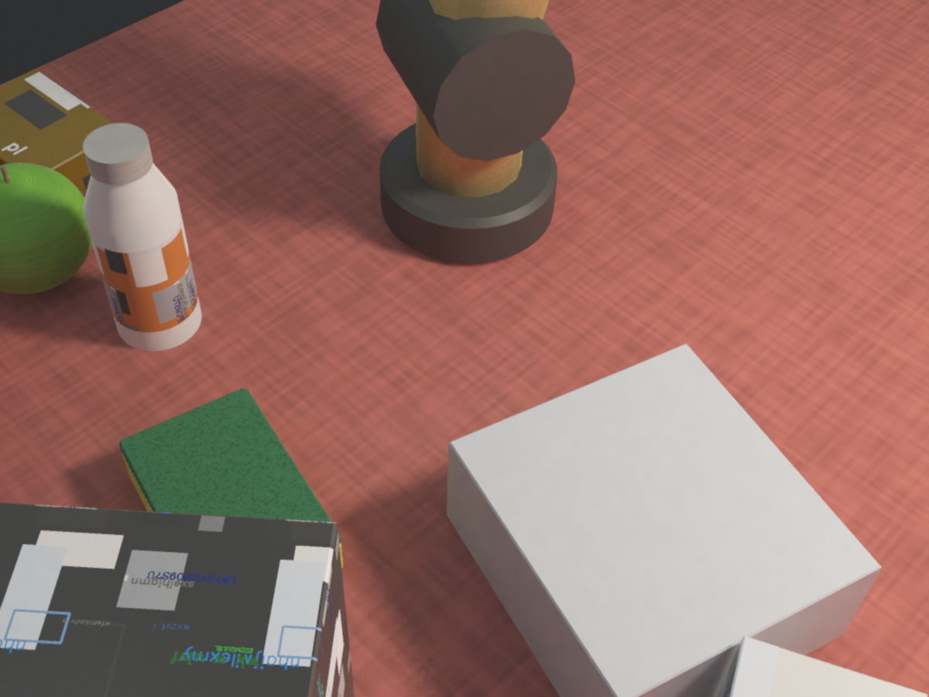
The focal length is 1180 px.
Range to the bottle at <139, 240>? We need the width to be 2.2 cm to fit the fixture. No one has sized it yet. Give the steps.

Physical size ≈ 4.5 cm
Edges: (94, 249), (183, 224)
Size in the image = √((183 − 94)² + (249 − 224)²) = 92 px
Distance = focal length × physical size / size in the image = 1180 × 4.5 / 92 = 57.7 cm
